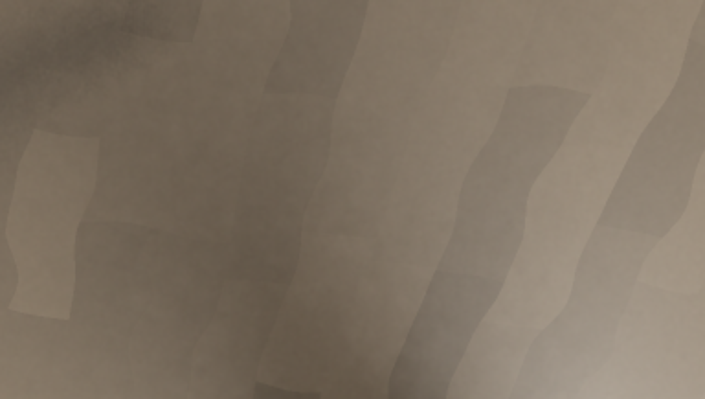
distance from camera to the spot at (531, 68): 27.8 cm
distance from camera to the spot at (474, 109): 28.4 cm
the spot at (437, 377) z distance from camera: 34.3 cm
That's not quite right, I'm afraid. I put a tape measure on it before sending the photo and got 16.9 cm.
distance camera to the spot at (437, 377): 16.9 cm
